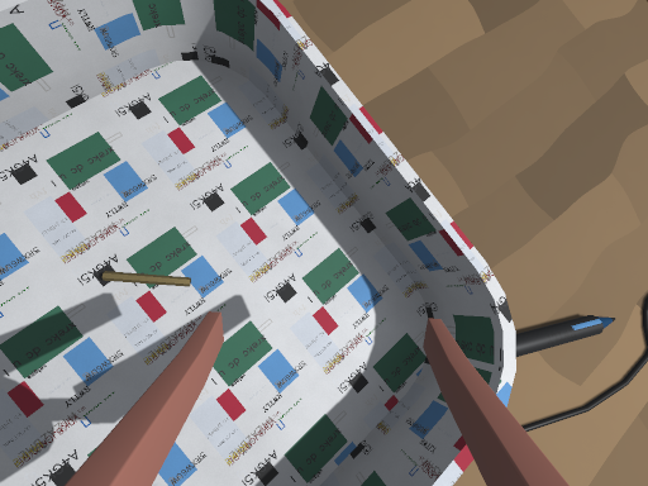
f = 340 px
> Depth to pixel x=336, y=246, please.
~23.5cm
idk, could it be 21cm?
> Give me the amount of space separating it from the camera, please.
~23.5cm
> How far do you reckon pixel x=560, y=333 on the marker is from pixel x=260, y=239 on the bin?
~22.7cm
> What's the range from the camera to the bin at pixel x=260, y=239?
~22.4cm
